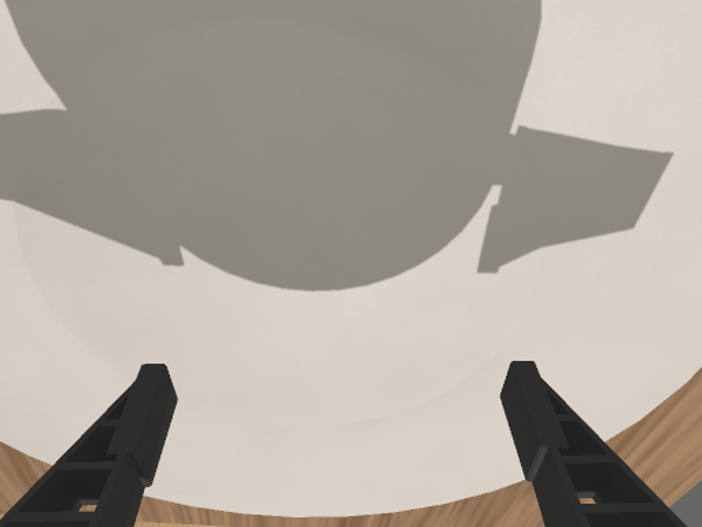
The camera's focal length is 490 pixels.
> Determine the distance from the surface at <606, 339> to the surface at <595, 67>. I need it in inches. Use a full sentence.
The vector from the surface at <606, 339> to the surface at <595, 67> has a length of 3.5 inches.
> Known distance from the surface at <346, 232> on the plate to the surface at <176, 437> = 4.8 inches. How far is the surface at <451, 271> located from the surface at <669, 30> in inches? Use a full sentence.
From the surface at <451, 271> to the surface at <669, 30> it is 3 inches.
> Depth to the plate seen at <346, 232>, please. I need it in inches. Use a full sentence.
The camera is separated from the plate seen at <346, 232> by 5.4 inches.
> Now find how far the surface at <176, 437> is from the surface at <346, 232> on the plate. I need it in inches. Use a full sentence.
The 3D distance between the surface at <346, 232> on the plate and the surface at <176, 437> comes to 4.8 inches.
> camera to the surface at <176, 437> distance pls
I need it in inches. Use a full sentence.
The camera is separated from the surface at <176, 437> by 7.8 inches.
